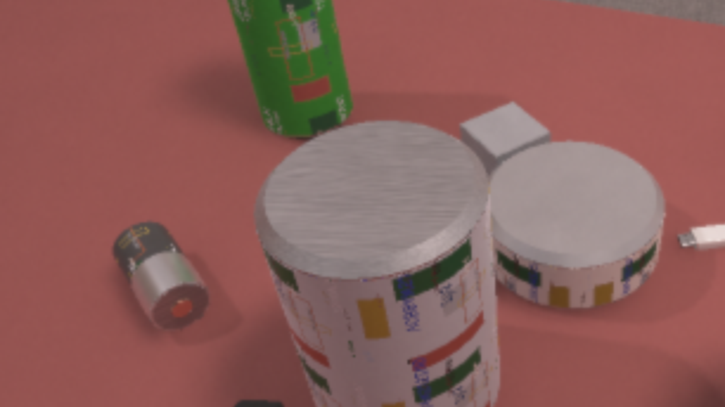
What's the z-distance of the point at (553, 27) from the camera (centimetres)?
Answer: 51 centimetres
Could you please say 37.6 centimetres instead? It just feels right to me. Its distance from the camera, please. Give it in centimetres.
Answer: 51 centimetres
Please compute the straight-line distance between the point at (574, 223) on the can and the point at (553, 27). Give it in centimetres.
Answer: 23.8 centimetres
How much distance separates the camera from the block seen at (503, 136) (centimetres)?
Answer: 37.2 centimetres
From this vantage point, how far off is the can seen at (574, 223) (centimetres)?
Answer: 31.7 centimetres
